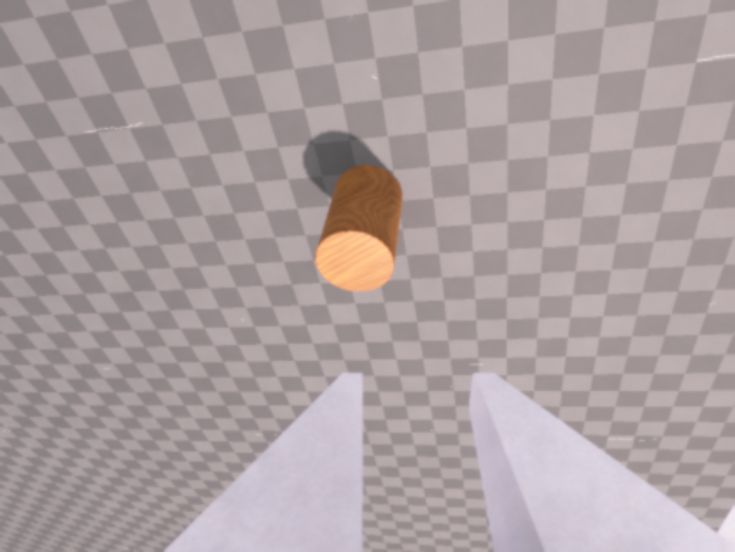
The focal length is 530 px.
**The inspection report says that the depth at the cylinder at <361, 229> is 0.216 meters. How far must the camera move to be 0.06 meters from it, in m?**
0.156

